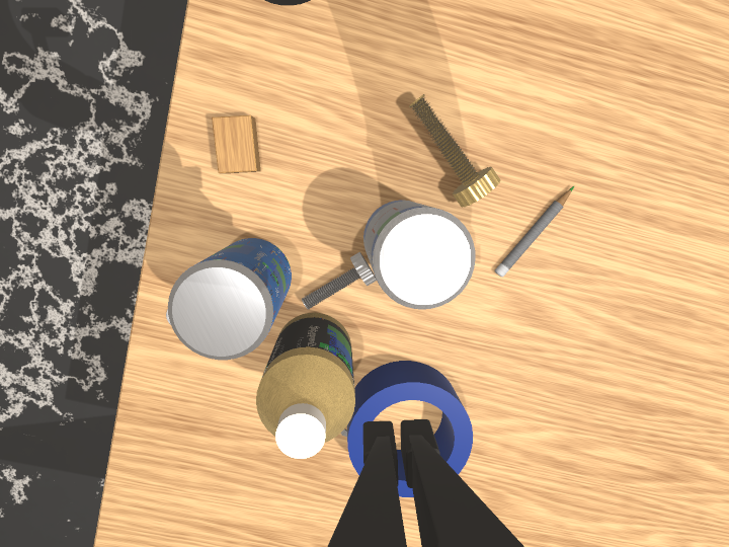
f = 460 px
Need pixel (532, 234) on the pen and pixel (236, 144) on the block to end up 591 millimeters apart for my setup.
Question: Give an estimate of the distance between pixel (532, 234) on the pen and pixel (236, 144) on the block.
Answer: 261 millimeters

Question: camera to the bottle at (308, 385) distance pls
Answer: 301 millimeters

